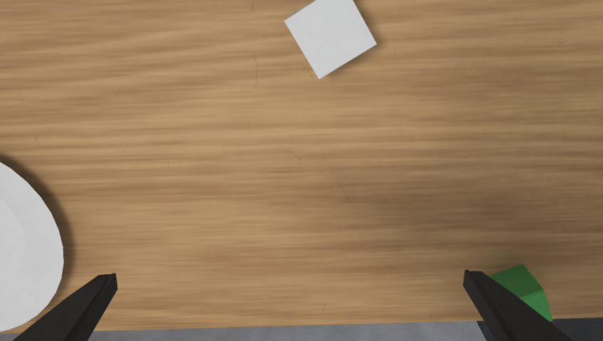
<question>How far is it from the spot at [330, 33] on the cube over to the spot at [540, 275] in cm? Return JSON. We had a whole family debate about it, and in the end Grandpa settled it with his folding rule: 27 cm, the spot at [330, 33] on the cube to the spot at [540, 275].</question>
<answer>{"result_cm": 27}</answer>
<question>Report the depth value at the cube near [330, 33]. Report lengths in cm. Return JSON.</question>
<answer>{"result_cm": 31.9}</answer>
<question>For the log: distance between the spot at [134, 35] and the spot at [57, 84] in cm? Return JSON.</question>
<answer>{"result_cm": 6.9}</answer>
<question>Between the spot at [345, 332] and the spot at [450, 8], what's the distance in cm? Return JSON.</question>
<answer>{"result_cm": 67.8}</answer>
